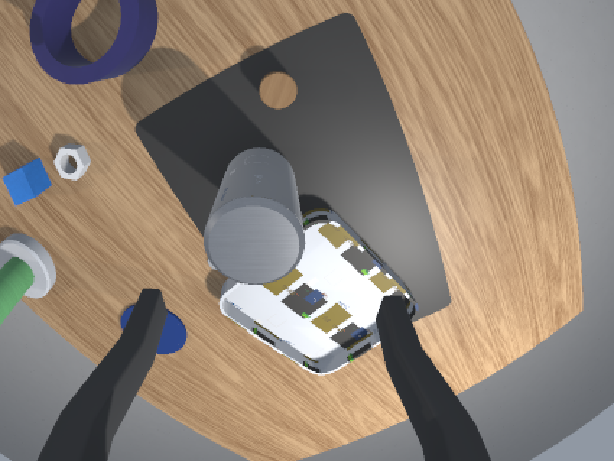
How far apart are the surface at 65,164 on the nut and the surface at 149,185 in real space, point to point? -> 95 millimeters
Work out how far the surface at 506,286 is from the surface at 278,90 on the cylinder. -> 393 millimeters
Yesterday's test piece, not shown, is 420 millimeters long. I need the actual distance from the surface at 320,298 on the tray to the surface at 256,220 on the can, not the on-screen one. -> 210 millimeters
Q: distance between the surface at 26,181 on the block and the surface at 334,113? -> 310 millimeters
